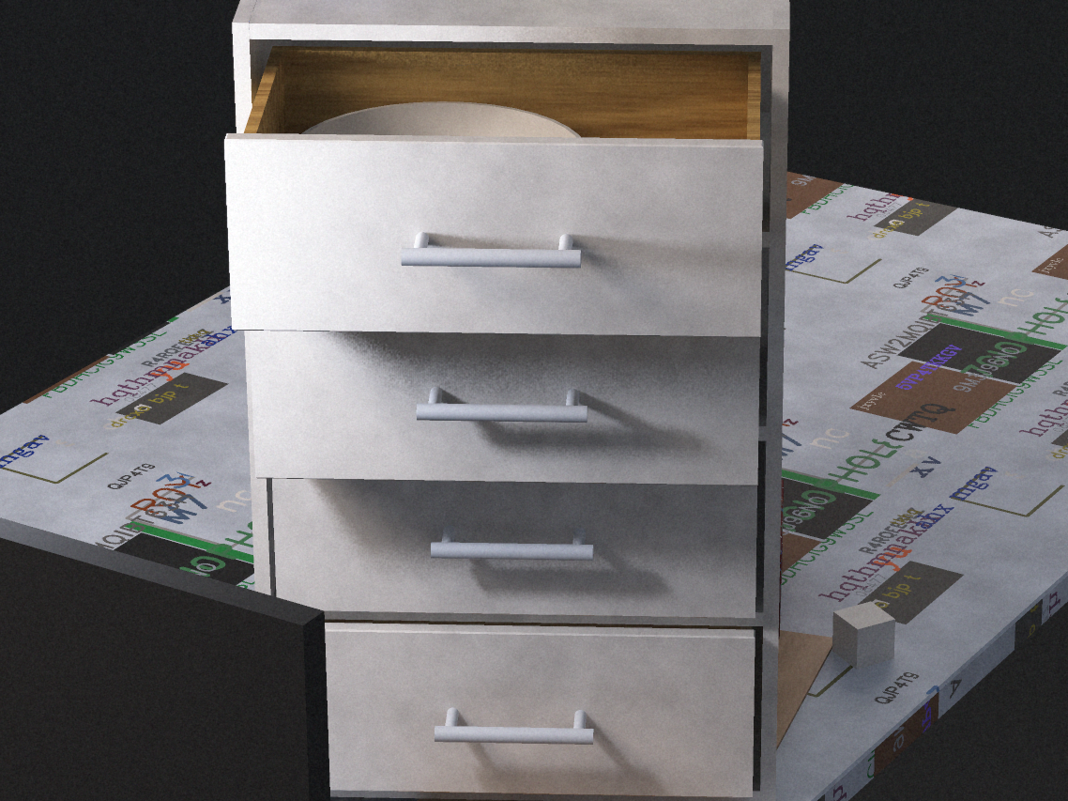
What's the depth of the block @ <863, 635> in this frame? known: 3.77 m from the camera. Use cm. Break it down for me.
Distance from the camera = 377.0 cm (from the question)
So the depth is 377.0 cm.
